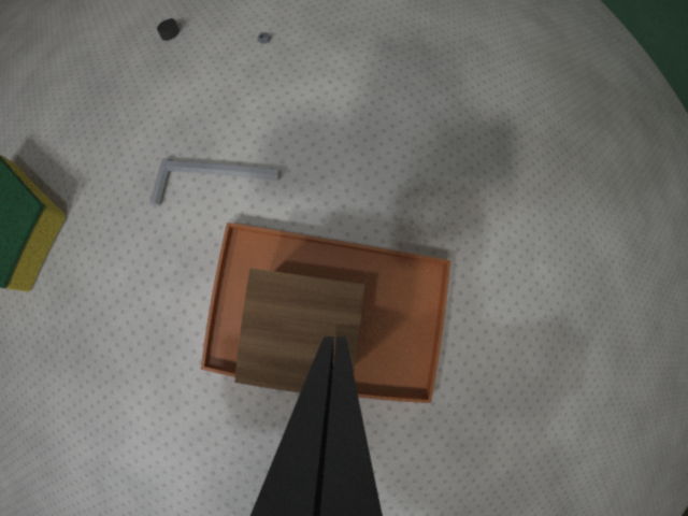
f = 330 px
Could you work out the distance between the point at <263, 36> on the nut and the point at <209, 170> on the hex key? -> Approximately 13.2cm
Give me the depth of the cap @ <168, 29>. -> Approximately 21.4cm
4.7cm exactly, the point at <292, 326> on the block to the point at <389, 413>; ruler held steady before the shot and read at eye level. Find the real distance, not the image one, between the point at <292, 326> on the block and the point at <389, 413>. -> 4.7cm
